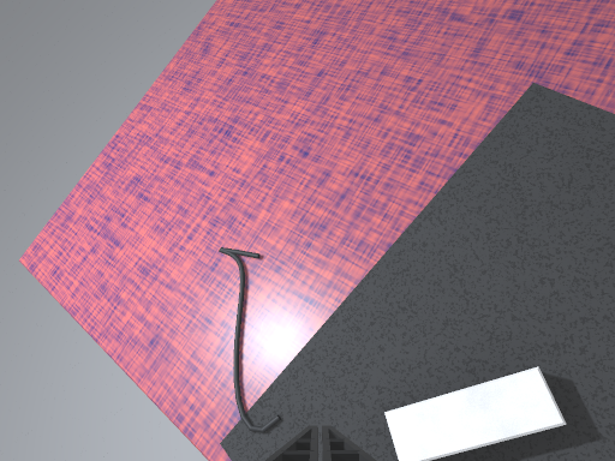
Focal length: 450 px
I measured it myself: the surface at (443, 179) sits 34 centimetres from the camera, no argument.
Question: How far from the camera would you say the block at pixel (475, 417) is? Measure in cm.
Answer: 25 centimetres.

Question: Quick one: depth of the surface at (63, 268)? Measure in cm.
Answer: 46.2 centimetres.

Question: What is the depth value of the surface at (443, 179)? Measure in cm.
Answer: 34 centimetres.

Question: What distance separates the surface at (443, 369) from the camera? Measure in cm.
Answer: 28.6 centimetres.

